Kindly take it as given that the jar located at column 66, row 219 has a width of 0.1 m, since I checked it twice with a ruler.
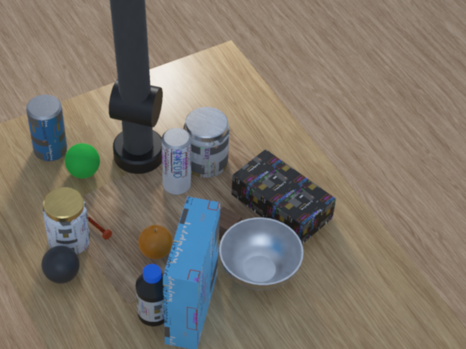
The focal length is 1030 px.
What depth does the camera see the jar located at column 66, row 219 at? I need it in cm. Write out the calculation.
Actual size ~ 10.0 cm (as stated)
Opposite edges: (45, 224), (87, 218)
Size in the image = sqrt((87 - 45)**2 + (224 - 218)**2) = 42 px
Distance from the camera = focal length * actual size / size in the image = 1030 * 10.0 / 42 = 245.2 cm
